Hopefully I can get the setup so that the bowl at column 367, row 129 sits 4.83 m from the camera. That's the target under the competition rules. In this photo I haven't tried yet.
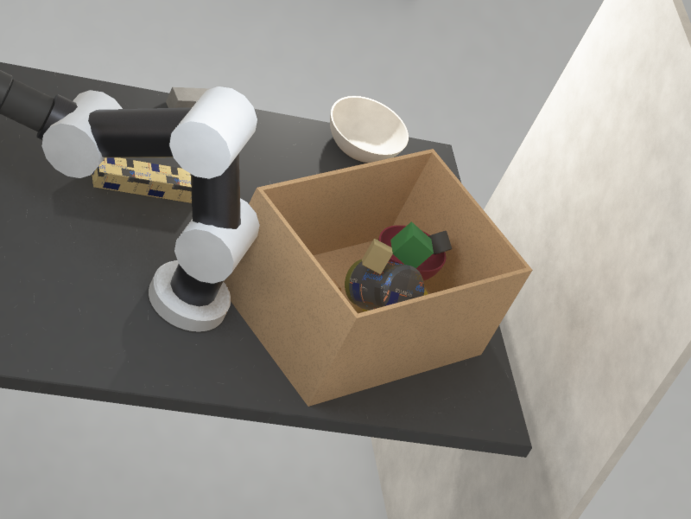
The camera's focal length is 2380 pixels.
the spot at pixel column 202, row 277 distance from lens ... 3.9 m
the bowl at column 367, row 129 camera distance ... 4.51 m
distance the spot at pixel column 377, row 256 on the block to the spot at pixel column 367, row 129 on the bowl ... 0.58 m
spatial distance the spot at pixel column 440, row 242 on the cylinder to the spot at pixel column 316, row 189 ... 0.24 m
